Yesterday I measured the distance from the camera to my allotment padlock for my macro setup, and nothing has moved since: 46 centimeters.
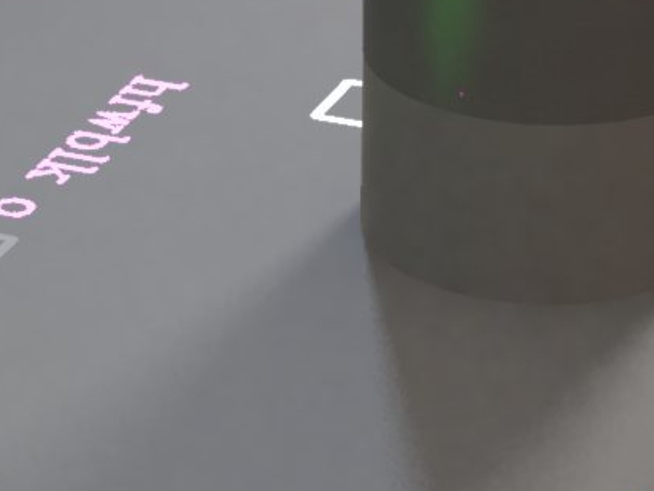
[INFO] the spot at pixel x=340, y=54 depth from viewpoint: 80 centimeters
